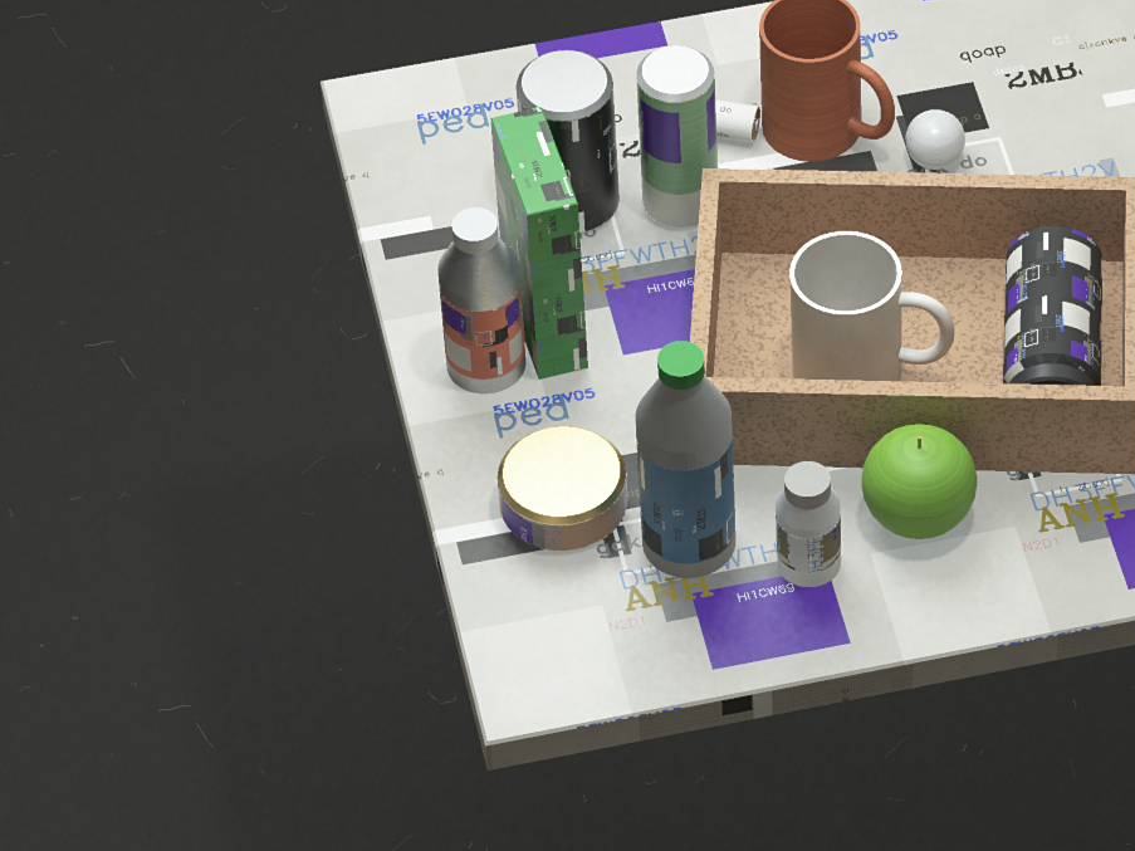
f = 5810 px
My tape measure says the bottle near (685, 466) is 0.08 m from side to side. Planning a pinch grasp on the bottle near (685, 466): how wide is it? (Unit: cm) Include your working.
Actual size: about 8.0 cm (your figure)
So the width is 8.0 cm.
